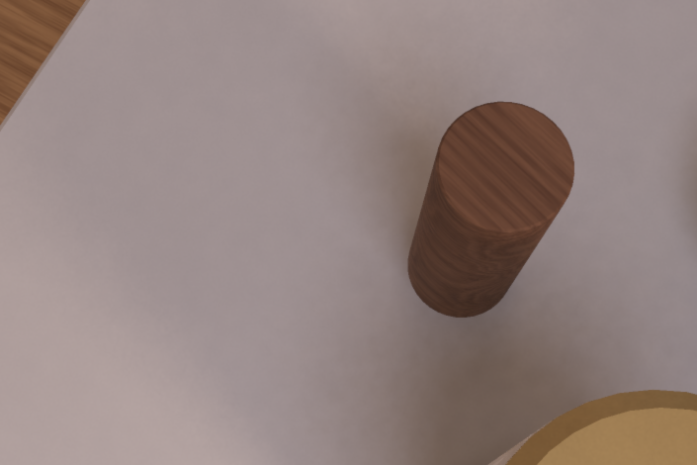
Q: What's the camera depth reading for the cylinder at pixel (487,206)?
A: The camera is 0.26 m from the cylinder at pixel (487,206).
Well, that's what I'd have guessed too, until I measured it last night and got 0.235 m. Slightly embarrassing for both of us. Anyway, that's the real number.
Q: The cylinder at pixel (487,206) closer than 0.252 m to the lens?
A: yes
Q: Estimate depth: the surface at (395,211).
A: It's 0.317 m away.
